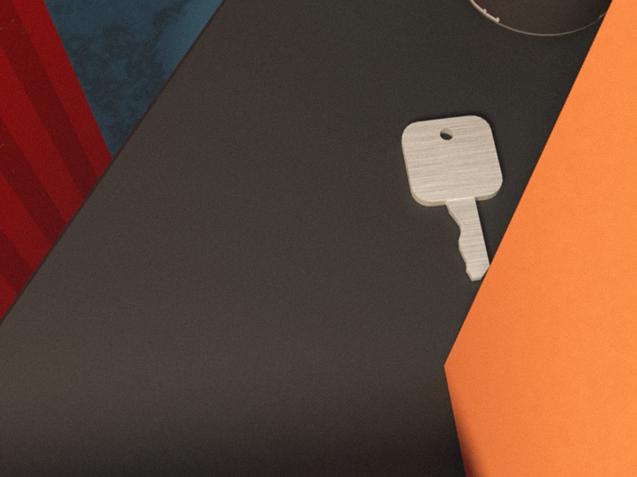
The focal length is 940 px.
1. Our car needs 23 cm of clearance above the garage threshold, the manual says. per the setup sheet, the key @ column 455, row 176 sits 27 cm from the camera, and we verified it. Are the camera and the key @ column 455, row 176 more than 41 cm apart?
No
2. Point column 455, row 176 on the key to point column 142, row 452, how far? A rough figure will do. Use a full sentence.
The 3D distance between point column 455, row 176 on the key and point column 142, row 452 comes to 12 cm.
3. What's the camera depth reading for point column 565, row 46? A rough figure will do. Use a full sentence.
The distance from the camera to point column 565, row 46 is 29 cm.
